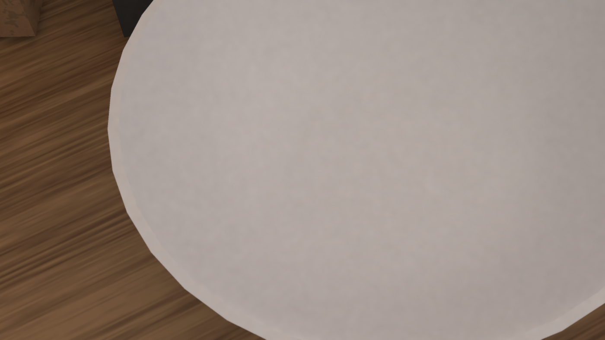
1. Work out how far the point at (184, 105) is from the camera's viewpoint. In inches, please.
11.5 inches
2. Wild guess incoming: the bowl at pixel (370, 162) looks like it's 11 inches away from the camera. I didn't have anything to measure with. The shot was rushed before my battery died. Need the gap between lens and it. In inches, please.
11.9 inches
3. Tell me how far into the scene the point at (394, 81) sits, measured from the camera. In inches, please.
12.5 inches
